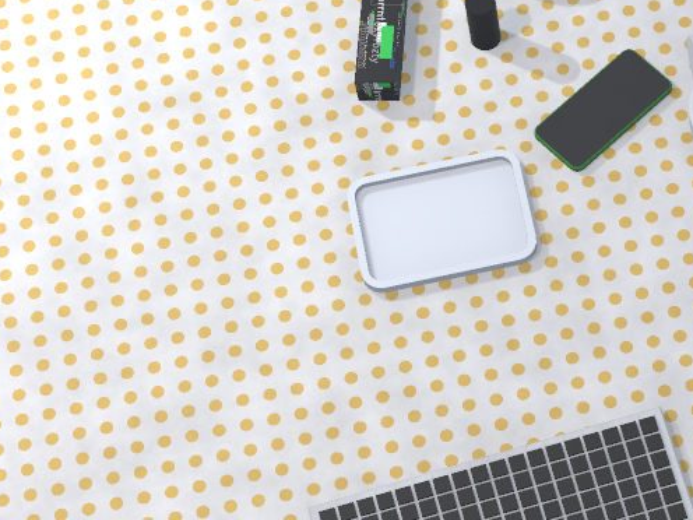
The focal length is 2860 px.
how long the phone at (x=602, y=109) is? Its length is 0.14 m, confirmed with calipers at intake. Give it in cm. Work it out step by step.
Real span: about 14.0 cm (from the question)
There's nothing to calculate: the length is 14.0 cm.
